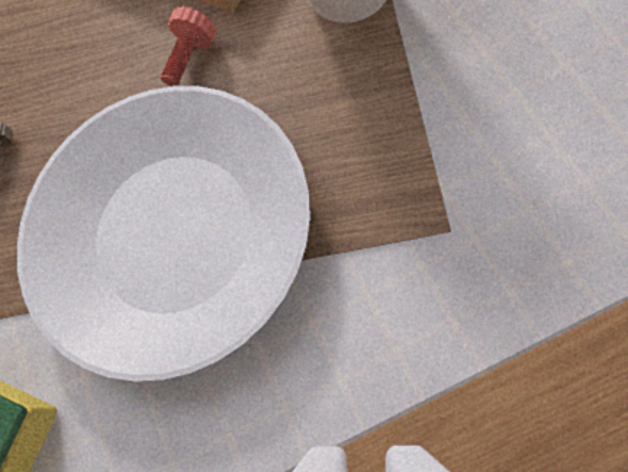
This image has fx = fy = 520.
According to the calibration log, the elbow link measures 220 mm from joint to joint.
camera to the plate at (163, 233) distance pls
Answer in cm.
30 cm.

